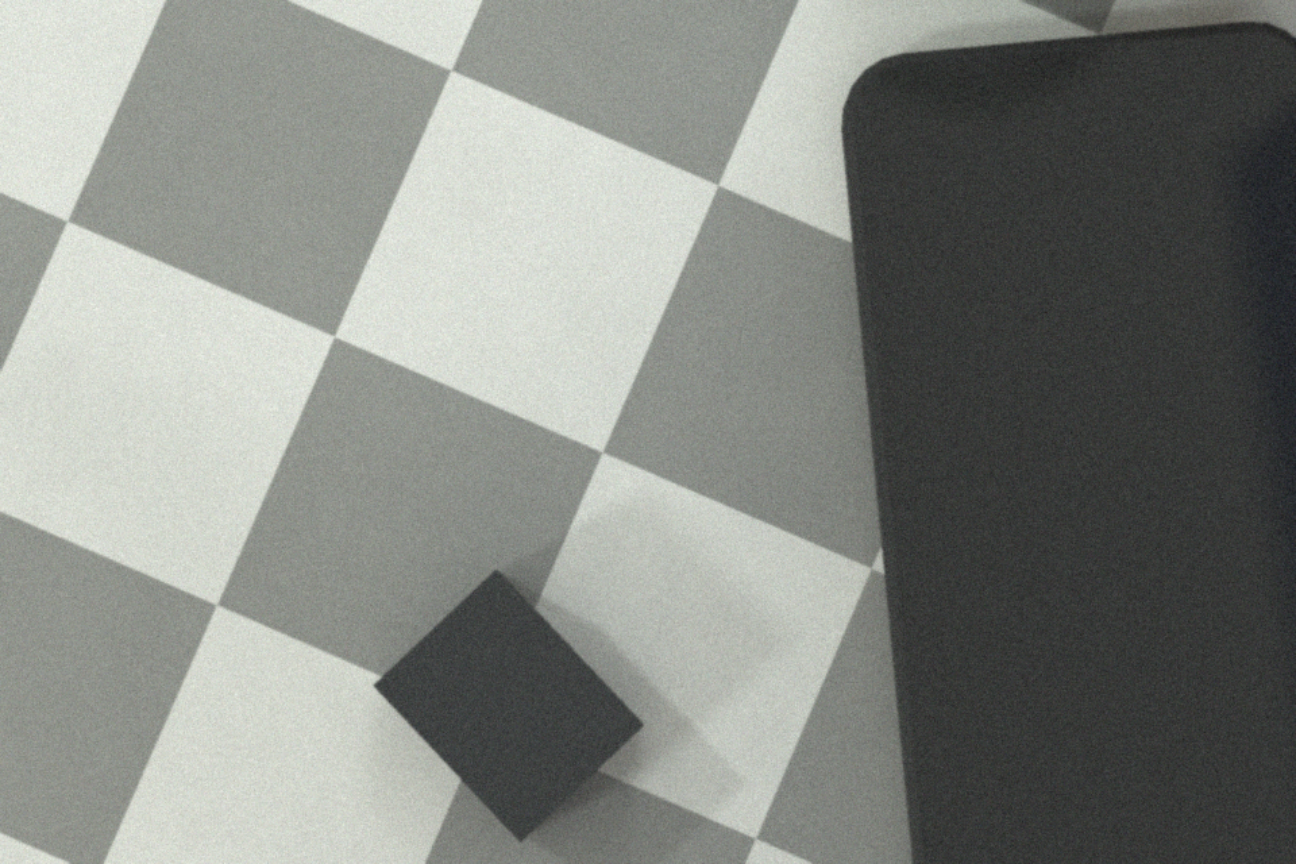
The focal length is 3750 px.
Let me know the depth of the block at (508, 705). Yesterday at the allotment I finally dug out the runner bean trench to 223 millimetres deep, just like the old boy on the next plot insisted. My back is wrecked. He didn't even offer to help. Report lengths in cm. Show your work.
Actual size ≈ 3.2 cm
Edge pixels: (435, 627), (582, 784)
Size in pixels = sqrt((582 - 435)^2 + (784 - 627)^2) = 215 px
Depth = focal length * actual size / size in pixels = 3750 * 3.2 / 215 = 55.8 cm
